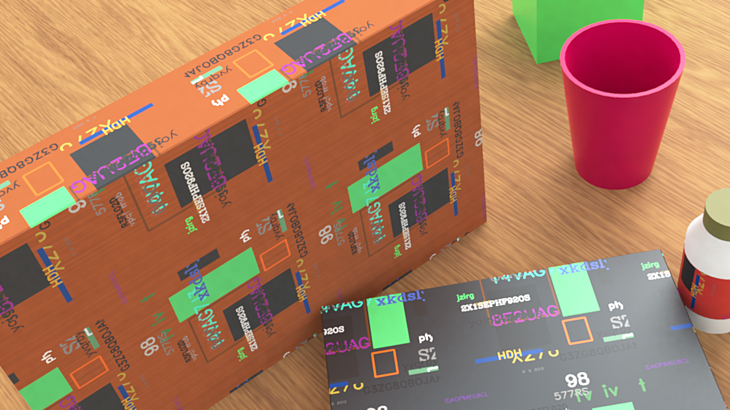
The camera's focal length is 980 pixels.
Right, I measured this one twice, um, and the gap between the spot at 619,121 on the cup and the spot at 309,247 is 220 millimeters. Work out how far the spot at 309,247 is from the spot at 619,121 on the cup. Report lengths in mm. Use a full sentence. The segment joining the spot at 619,121 on the cup and the spot at 309,247 has a length of 220 millimeters.
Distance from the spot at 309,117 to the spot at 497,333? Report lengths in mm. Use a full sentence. The 3D distance between the spot at 497,333 and the spot at 309,117 comes to 181 millimeters.
